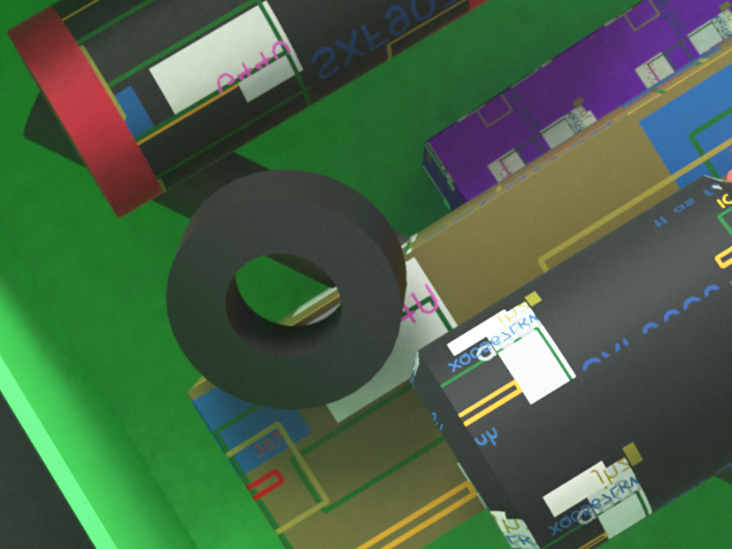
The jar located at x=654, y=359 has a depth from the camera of 63.6 centimetres.
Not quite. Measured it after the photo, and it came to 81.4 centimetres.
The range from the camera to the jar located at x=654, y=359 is 81.4 centimetres.
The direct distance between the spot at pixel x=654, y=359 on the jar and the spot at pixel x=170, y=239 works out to 33.3 centimetres.
